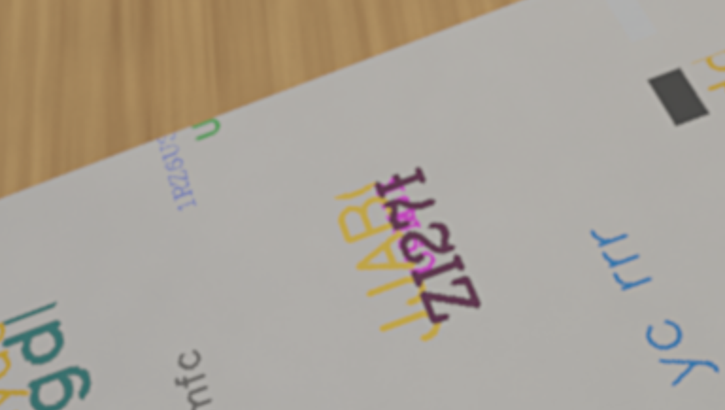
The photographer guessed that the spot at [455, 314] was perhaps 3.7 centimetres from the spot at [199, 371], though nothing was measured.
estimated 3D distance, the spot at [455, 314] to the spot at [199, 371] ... 5 centimetres.
